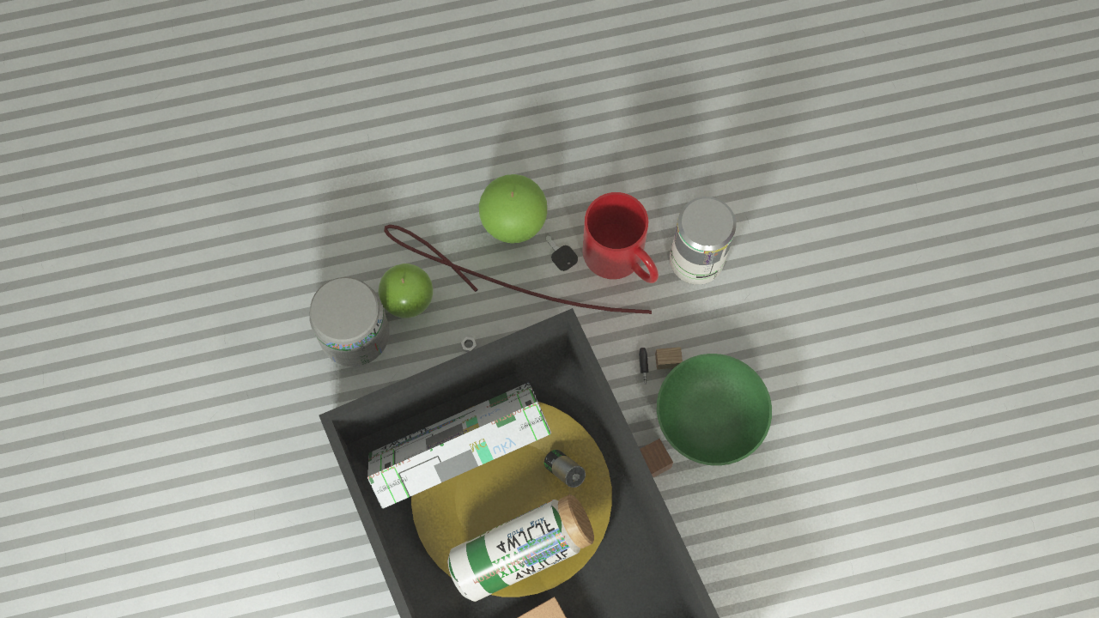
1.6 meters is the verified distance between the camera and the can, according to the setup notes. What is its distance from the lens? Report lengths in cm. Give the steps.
Depth = 160.0 cm (given)
There's nothing to calculate: the depth is 160.0 cm.
